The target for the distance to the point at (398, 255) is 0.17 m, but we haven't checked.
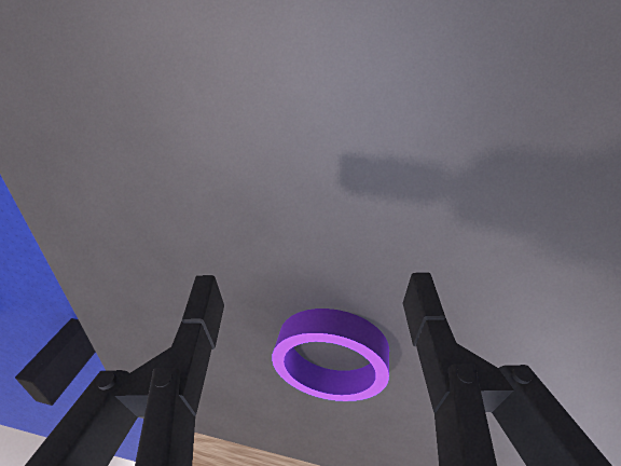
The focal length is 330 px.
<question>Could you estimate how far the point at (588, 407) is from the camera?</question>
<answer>0.267 m.</answer>
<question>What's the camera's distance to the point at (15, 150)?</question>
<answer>0.228 m.</answer>
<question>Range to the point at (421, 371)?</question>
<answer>0.283 m.</answer>
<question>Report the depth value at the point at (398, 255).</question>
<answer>0.215 m.</answer>
